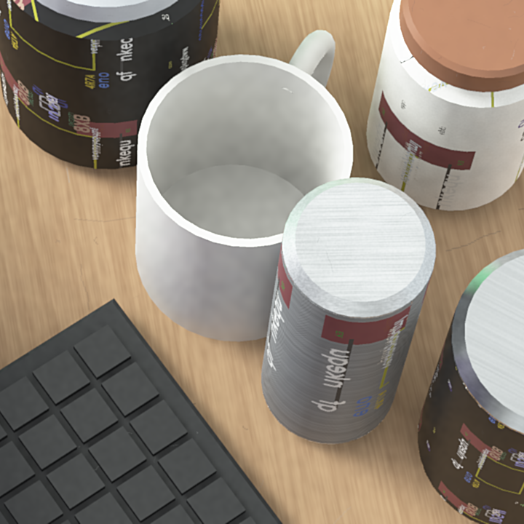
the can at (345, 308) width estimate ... 2 in
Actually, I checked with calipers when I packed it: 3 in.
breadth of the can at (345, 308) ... 3 in
